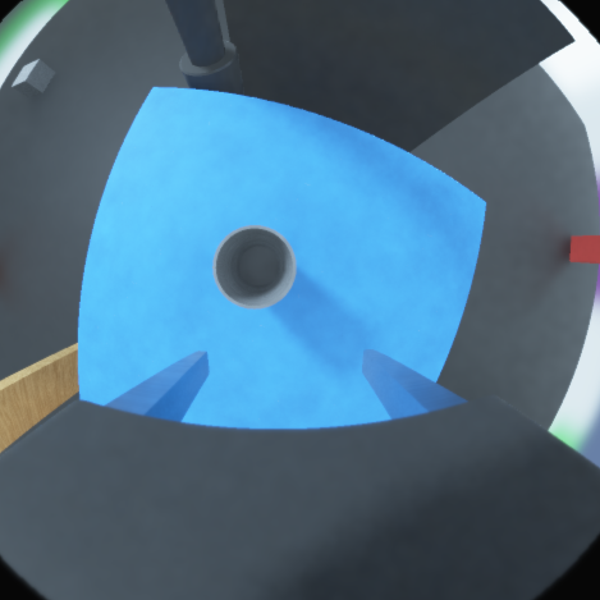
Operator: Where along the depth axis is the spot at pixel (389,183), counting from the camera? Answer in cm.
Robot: 29 cm.
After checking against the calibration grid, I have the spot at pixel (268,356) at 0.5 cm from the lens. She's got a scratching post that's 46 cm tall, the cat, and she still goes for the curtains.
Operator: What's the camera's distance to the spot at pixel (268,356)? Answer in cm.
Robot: That 0.5 cm doesn't fit this picture. I'd estimate 31 cm.
